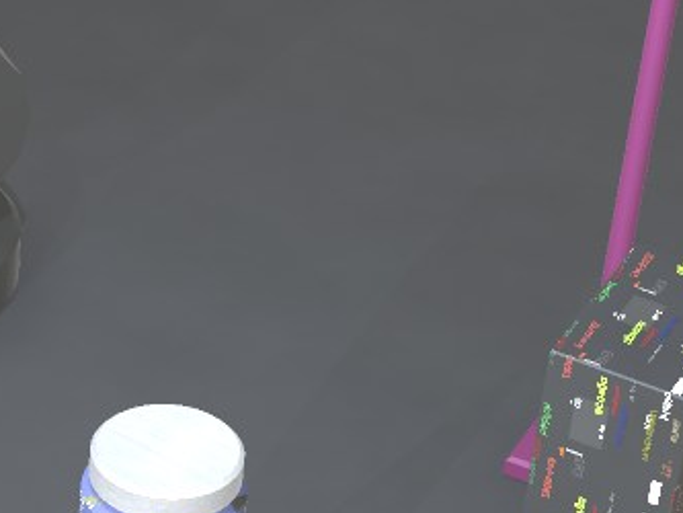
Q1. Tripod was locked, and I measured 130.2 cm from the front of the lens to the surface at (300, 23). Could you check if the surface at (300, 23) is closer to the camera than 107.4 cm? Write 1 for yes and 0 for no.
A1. 0

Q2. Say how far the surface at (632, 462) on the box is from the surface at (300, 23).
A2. 43.8 cm

